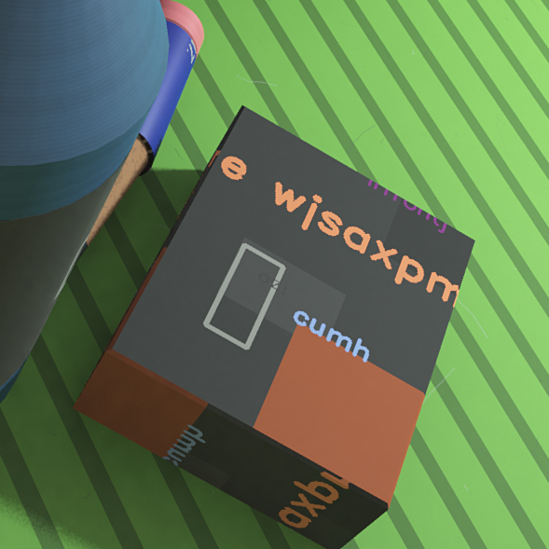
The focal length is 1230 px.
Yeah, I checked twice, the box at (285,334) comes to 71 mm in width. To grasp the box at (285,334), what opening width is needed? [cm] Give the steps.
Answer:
True span = 7.1 cm, as given
So the width is 7.1 cm.
